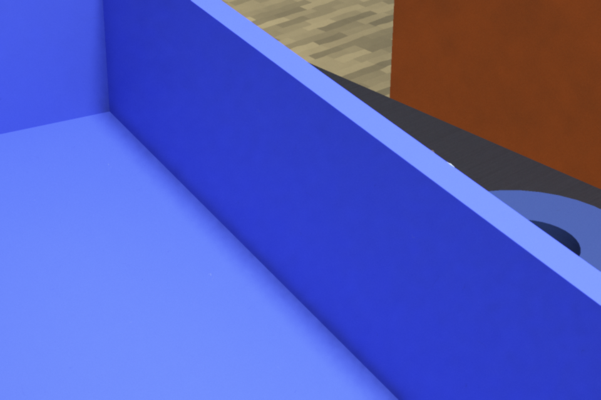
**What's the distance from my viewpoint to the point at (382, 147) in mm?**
353 millimeters

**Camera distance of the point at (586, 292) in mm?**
291 millimeters

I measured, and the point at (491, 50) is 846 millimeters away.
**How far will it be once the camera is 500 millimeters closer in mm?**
346 millimeters

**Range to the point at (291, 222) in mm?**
412 millimeters

